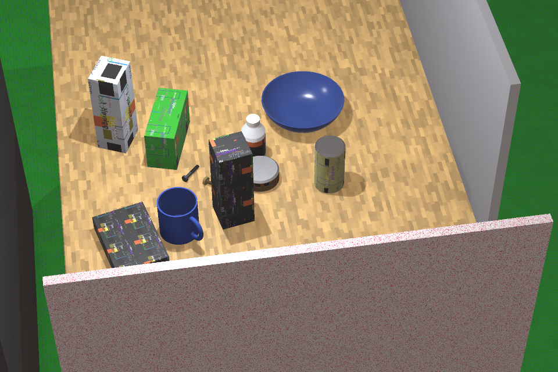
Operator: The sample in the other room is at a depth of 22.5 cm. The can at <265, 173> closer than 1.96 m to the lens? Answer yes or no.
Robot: No.
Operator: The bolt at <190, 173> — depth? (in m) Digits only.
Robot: 2.95
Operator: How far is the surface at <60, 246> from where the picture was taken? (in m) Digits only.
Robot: 3.91
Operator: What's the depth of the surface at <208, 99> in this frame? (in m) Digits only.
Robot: 3.13
